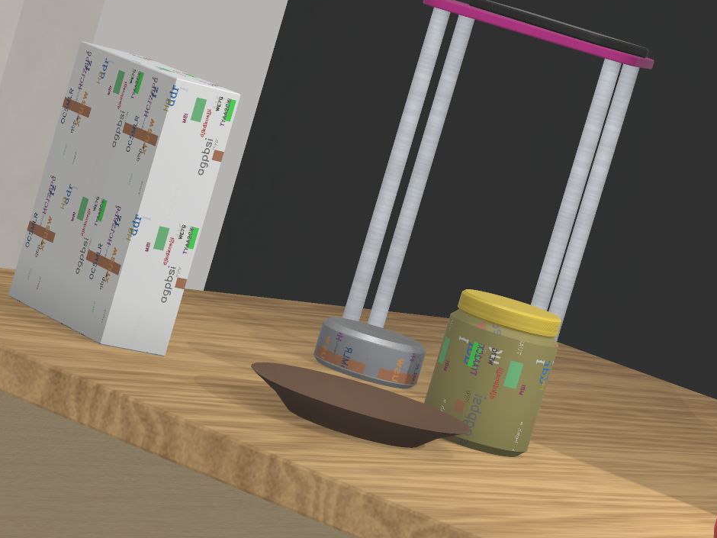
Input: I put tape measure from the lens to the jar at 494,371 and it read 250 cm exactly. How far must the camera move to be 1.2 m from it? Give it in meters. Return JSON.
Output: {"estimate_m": 1.3}
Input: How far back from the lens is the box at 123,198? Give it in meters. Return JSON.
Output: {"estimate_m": 2.49}
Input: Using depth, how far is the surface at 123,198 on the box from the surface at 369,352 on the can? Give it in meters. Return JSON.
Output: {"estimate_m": 0.3}
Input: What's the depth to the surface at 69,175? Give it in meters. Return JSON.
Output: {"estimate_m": 2.55}
